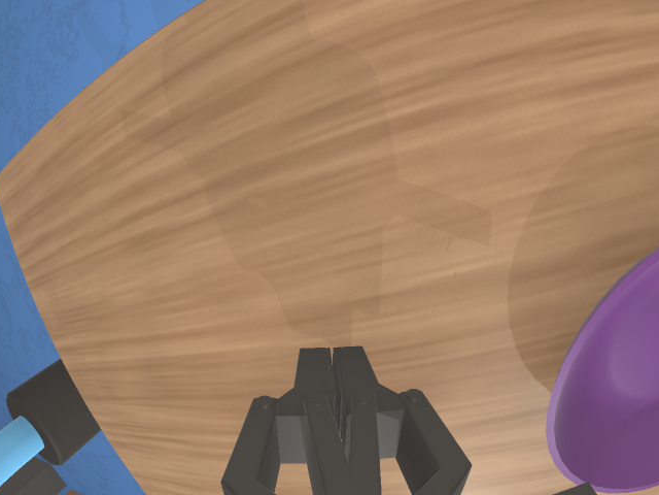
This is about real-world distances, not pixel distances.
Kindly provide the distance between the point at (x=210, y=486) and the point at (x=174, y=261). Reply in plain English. The vector from the point at (x=210, y=486) to the point at (x=174, y=261) has a length of 16.5 cm.
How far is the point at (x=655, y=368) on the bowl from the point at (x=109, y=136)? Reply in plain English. The Euclidean distance from the point at (x=655, y=368) on the bowl to the point at (x=109, y=136) measures 26.6 cm.
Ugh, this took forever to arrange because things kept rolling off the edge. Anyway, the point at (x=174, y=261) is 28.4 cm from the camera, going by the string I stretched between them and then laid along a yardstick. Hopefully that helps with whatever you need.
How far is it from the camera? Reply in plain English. The distance from the camera to the point at (x=174, y=261) is 28.4 cm.
